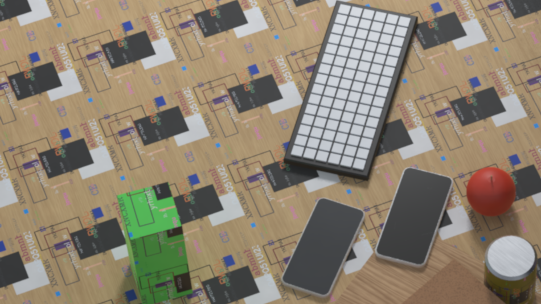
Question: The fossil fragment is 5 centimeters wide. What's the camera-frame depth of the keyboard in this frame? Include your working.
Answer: True size ≈ 13.2 cm
Edges: (310, 77), (392, 102)
Apparent size = √((392 - 310)² + (102 - 77)²) = 86 px
Focal length ≈ 2600 px
Distance from the camera = focal length × true size / apparent size = 2600 × 13.2 / 86 = 399.1 cm
